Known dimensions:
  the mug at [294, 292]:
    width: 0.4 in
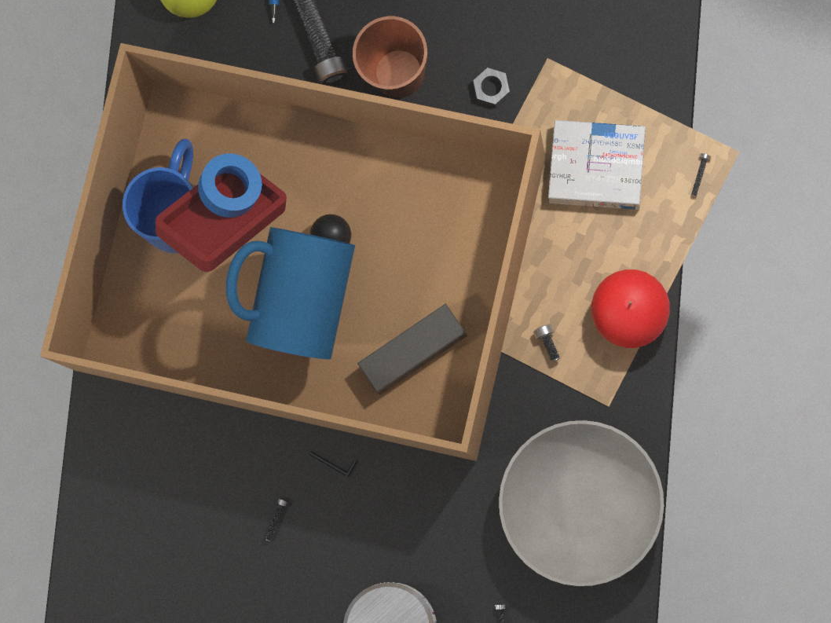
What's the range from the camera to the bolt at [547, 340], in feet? I'd estimate 6.4 feet.
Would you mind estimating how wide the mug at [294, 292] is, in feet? Roughly 0.4 feet. The 0.4 in figure must have the wrong number or unit.
